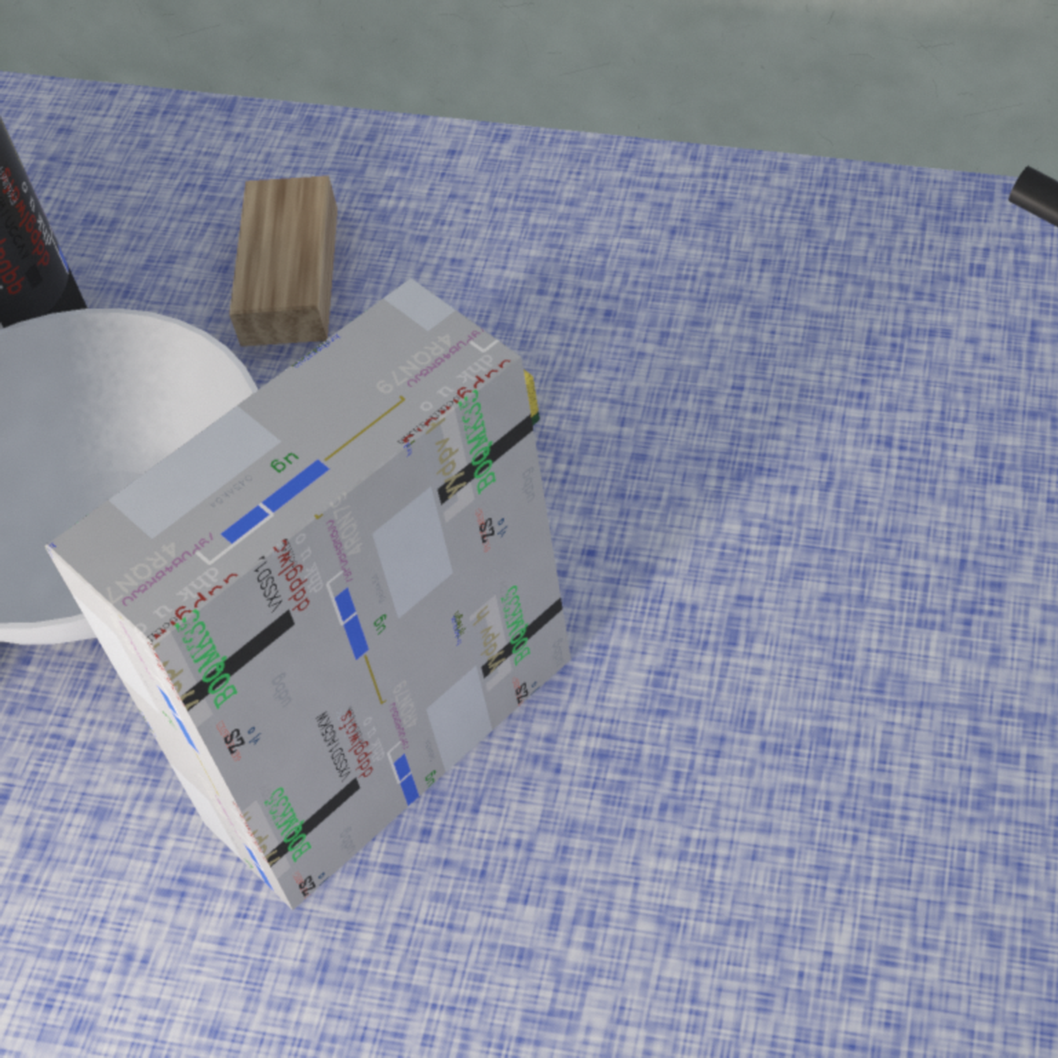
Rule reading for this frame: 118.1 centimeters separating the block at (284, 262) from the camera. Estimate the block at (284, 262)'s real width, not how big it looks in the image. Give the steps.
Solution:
Depth ~ 118.1 cm (from the question)
Edges: (236, 257), (332, 265)
Size in pixels = sqrt((332 - 236)**2 + (265 - 257)**2) = 96 px
Focal length ~ 1730 px
True size = depth * size in pixels / focal length = 118.1 * 96 / 1730 = 6.6 cm
